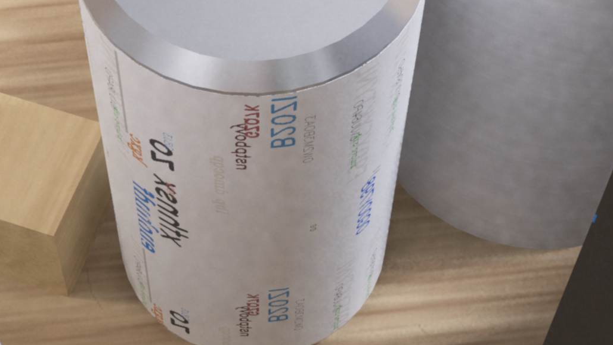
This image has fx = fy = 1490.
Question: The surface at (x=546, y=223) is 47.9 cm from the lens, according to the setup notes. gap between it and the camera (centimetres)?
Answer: 47.9 centimetres

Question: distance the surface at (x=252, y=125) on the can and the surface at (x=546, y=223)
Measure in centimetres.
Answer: 16 centimetres

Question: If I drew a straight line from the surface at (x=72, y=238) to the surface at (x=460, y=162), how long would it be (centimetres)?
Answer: 12.3 centimetres

